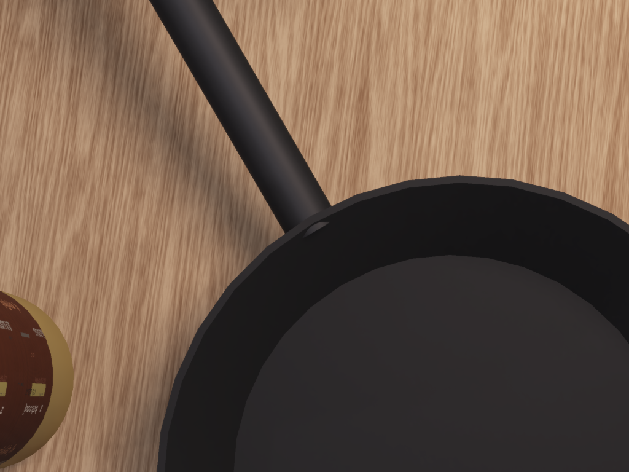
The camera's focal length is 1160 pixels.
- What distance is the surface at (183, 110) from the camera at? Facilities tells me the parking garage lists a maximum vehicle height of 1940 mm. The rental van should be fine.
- 512 mm
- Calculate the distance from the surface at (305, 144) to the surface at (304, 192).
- 54 mm
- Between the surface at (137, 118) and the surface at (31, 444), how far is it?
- 147 mm
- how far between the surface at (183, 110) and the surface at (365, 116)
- 80 mm
